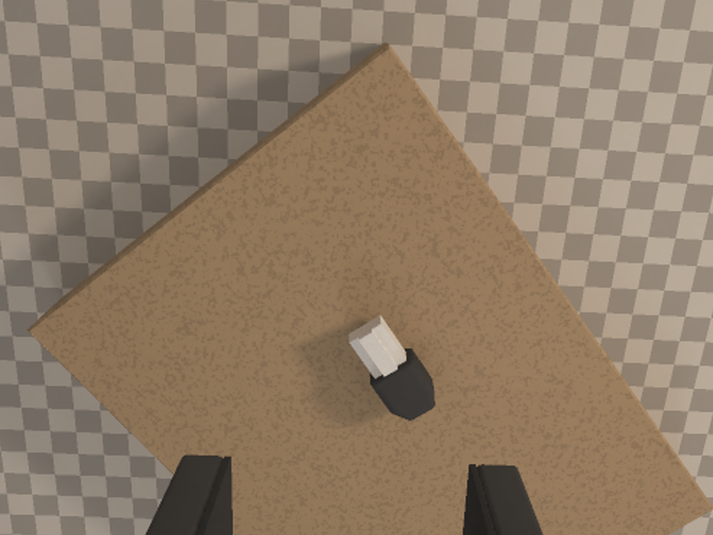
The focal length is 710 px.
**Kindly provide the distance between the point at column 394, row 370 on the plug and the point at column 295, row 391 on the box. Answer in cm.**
3.6 centimeters

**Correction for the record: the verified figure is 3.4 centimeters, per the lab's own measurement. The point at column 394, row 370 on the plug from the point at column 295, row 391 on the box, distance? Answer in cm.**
3.4 centimeters

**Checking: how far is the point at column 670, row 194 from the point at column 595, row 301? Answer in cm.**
4.2 centimeters

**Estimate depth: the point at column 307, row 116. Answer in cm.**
19.2 centimeters

